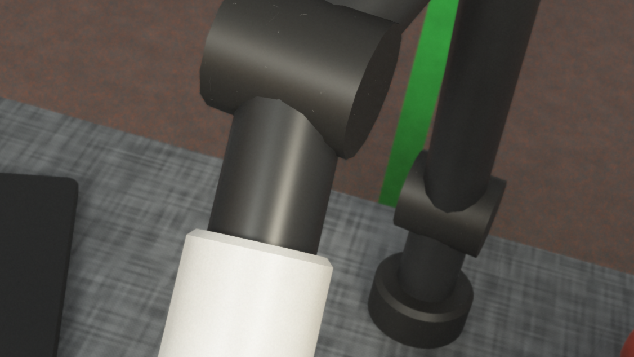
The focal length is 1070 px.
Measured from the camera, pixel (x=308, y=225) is 39.3 centimetres away.
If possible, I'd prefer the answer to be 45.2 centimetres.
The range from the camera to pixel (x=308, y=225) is 39.3 centimetres.
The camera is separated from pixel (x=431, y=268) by 72.8 centimetres.
